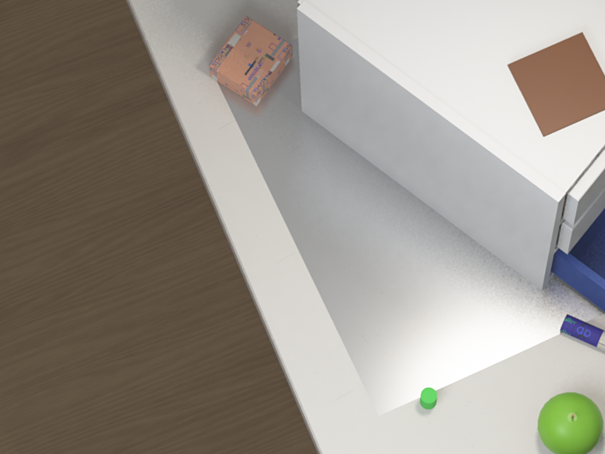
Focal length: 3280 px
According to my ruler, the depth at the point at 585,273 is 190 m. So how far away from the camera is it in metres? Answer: 190 m can't be right. It looks like about 3.14 m.
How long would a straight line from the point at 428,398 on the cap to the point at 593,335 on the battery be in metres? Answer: about 0.17 m
